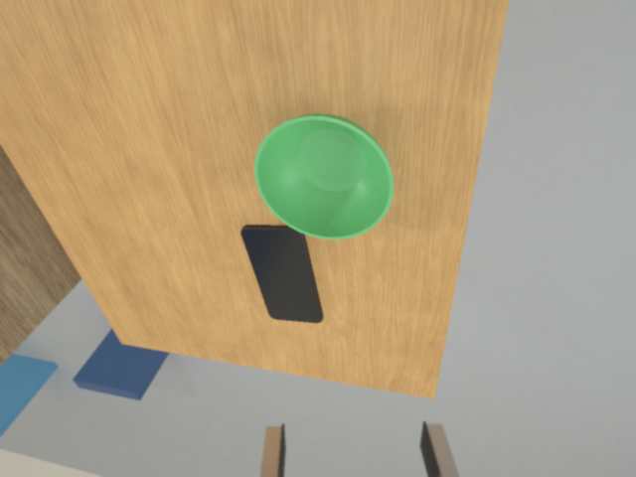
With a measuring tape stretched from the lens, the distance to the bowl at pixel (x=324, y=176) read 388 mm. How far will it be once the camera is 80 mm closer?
308 mm
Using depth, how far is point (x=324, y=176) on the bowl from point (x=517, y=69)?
963 mm
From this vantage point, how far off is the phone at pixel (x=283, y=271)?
478 mm
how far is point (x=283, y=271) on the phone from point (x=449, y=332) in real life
1507 mm
